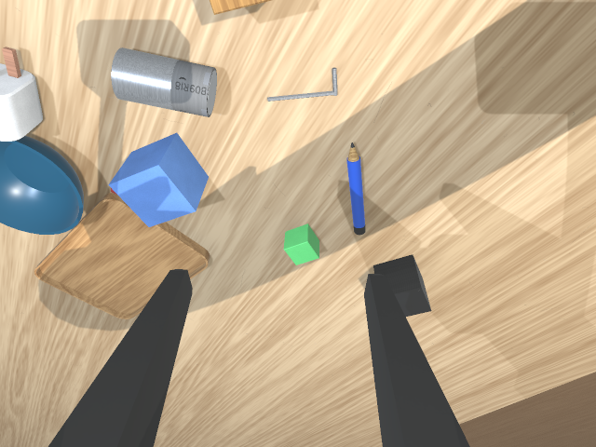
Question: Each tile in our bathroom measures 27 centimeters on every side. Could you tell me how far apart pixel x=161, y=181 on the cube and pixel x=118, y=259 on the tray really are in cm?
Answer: ~17 centimeters.

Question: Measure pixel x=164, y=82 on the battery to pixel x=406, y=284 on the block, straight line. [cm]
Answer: ~27 centimeters.

